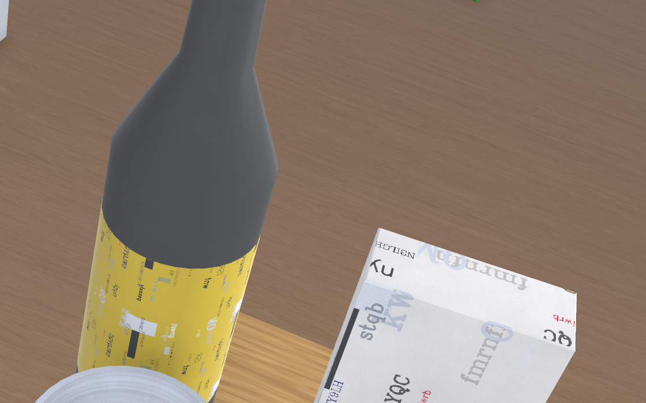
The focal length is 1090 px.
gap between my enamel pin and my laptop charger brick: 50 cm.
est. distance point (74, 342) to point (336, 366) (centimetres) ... 128.6
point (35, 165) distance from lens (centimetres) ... 200.3
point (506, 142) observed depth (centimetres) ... 245
